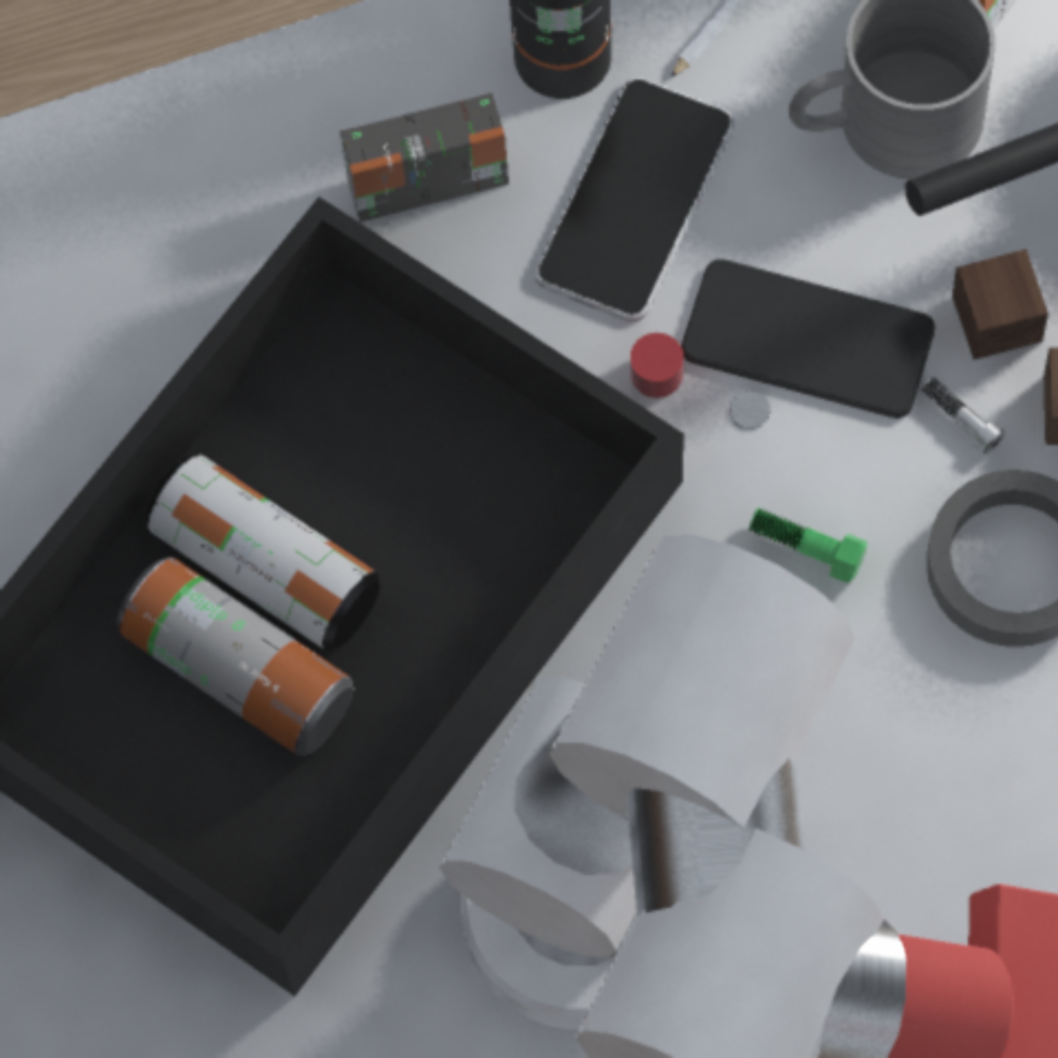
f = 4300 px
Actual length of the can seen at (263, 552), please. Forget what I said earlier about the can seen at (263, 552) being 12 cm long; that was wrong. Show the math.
Depth ~ 246.7 cm
Edges: (162, 485), (365, 620)
Apparent size = sqrt((365 - 162)**2 + (620 - 485)**2) = 244 px
Actual size = depth * apparent size / focal length = 246.7 * 244 / 4300 = 14.0 cm
